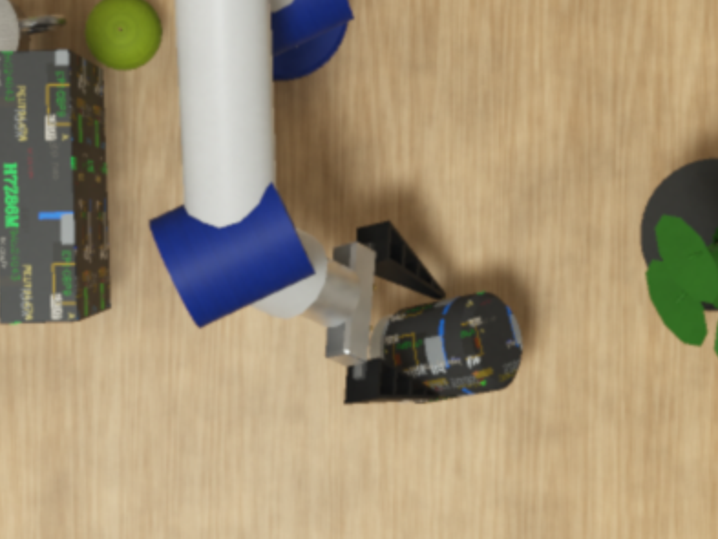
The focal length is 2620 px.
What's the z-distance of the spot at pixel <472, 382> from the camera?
Depth: 209 centimetres.
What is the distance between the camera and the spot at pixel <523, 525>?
It's about 223 centimetres away.
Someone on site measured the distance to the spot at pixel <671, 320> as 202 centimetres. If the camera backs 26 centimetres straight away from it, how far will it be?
Going by the figure you gave, it's 228 centimetres.
